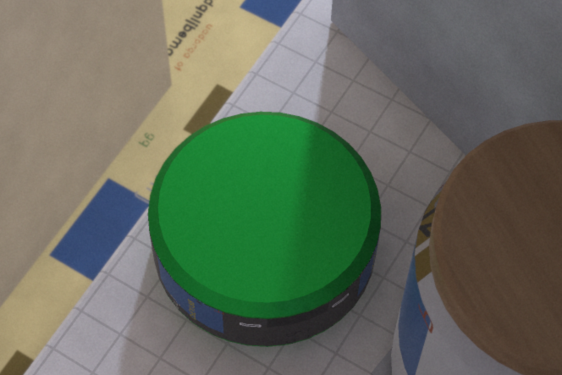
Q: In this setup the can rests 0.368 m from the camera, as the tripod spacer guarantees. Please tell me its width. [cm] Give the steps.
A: Distance from the camera = 36.8 cm, as given
Edges: (149, 229), (379, 229)
Span in pixels = 379 - 149 = 230 px
Focal length ≈ 1290 px
Real span = distance from the camera × span in pixels / focal length = 36.8 × 230 / 1290 = 6.6 cm
